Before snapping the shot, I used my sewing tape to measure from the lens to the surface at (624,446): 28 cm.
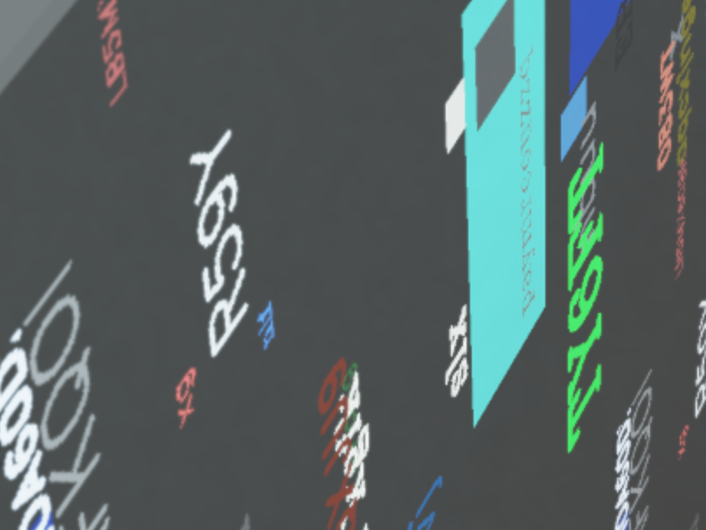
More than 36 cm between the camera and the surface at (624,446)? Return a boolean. False
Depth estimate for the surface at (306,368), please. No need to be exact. 20 cm
